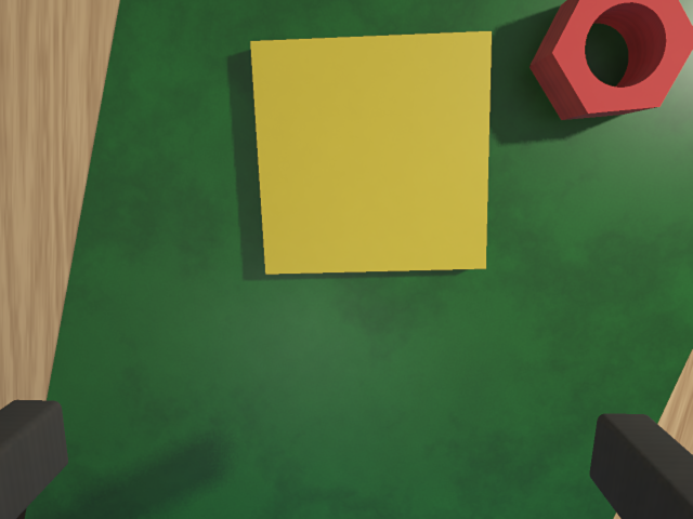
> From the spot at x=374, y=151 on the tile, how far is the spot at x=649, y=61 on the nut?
Just about 93 mm.
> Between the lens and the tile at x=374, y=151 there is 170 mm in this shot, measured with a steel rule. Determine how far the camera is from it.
170 mm from the camera.
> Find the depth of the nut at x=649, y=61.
That's 157 mm.
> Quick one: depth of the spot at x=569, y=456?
It's 200 mm away.
